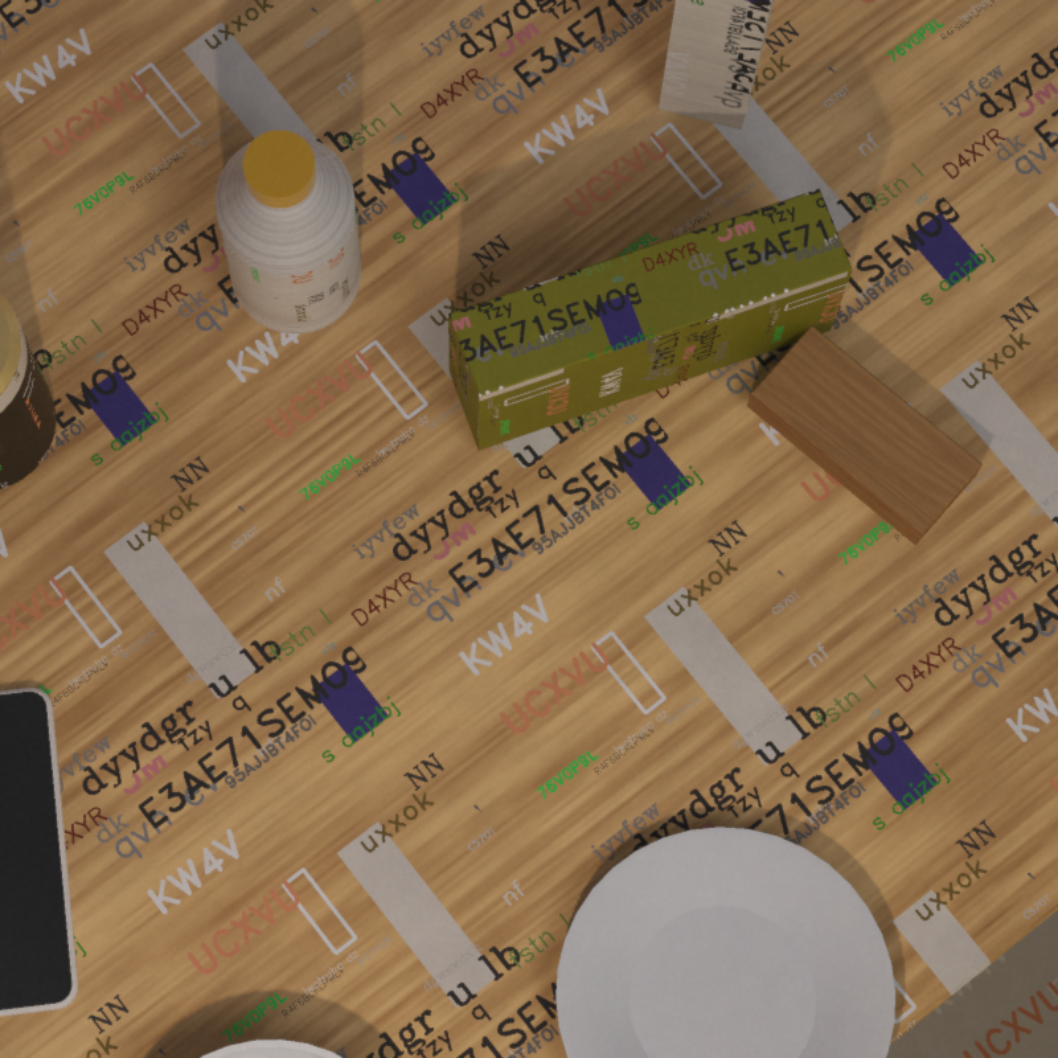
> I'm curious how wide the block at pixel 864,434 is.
roughly 0.05m
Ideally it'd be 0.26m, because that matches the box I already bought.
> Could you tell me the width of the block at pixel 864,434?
roughly 0.05m
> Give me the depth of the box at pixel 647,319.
roughly 1.33m
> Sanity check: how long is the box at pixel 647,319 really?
roughly 0.18m
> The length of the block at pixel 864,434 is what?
roughly 0.1m
